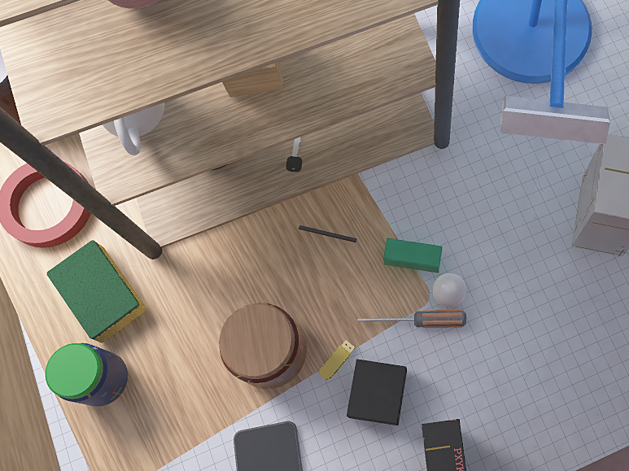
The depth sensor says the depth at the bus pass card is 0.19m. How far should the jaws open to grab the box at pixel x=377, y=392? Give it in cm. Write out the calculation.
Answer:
Depth ≈ 102.6 cm
Endpoints: (351, 388), (402, 396)
Span in pixels = √((402 - 351)² + (396 - 388)²) = 52 px
Focal length ≈ 910 px
Actual span = depth × span in pixels / focal length = 102.6 × 52 / 910 = 5.9 cm
